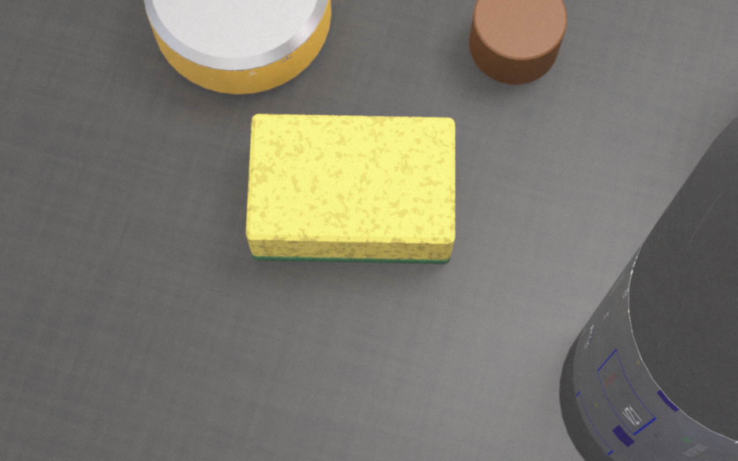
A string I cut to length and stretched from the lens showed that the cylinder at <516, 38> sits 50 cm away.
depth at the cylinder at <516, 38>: 50 cm.
